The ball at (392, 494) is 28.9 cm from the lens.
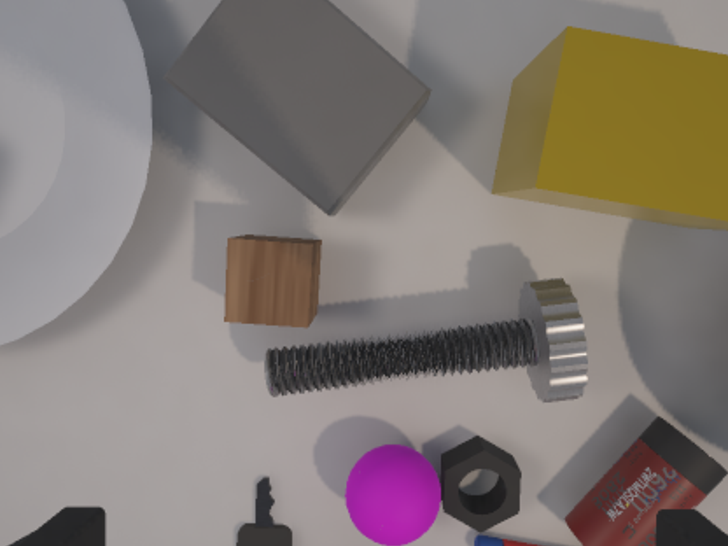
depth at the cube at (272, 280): 28.7 cm.
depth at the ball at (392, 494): 28.9 cm.
